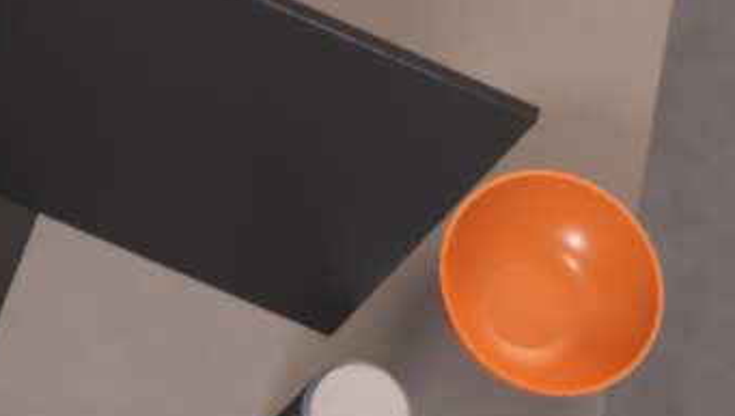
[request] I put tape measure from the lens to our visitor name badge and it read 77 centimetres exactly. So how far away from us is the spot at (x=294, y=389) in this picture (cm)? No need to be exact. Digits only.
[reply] 236
